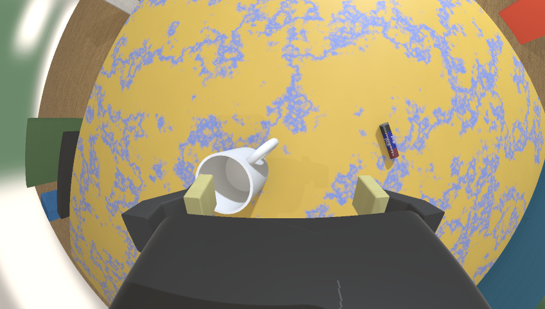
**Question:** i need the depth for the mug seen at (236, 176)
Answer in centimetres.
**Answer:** 29 centimeters

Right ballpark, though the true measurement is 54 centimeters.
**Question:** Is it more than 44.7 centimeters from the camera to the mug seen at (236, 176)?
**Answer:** Yes

